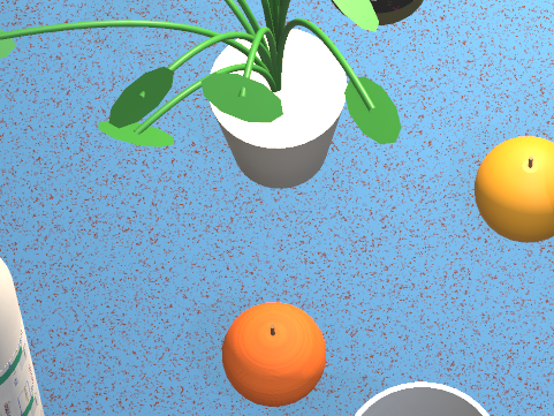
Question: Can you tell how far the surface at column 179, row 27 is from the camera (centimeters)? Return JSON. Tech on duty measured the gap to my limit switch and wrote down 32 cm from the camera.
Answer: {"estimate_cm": 171}

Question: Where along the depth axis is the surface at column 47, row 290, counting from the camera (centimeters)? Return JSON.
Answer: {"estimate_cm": 182}

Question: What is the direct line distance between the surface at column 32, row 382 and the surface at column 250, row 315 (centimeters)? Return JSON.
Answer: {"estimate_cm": 14}

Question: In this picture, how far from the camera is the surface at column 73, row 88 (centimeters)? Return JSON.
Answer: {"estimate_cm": 189}

